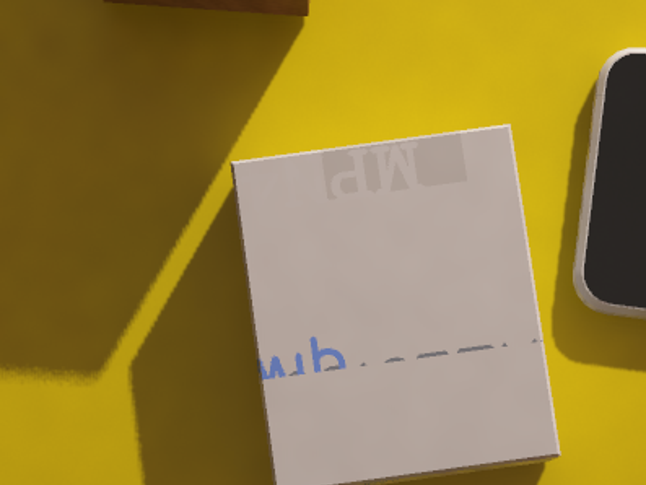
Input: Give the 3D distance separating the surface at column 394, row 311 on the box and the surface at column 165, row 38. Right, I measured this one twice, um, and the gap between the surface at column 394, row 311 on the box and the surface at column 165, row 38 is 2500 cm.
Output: 2500 cm can't be right. It looks like about 10.2 cm.
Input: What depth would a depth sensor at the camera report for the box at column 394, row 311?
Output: 48.2 cm
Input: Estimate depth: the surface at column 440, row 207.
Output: 48.6 cm
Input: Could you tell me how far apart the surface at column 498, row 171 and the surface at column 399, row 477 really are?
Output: 8 cm
